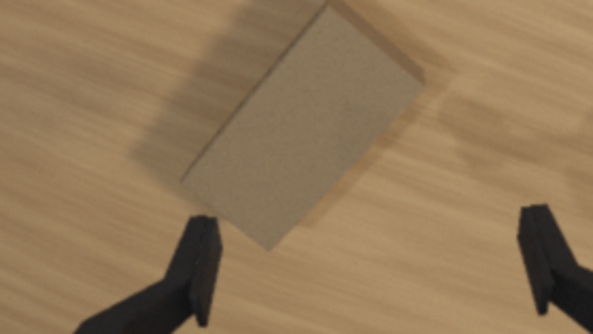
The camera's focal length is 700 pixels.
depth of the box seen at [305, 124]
8.5 in

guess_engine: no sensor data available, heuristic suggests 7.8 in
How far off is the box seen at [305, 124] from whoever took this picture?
8.5 in

